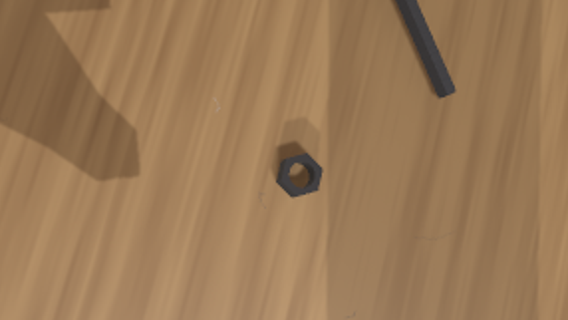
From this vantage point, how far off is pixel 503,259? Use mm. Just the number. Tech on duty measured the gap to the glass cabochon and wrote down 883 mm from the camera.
266
